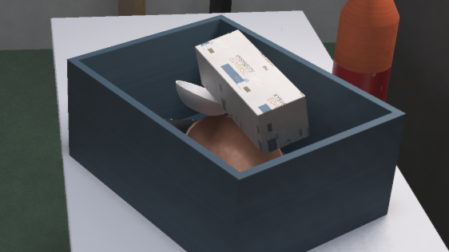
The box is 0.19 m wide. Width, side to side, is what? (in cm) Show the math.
True size: about 19.0 cm (as stated)
Answer: 19.0 cm
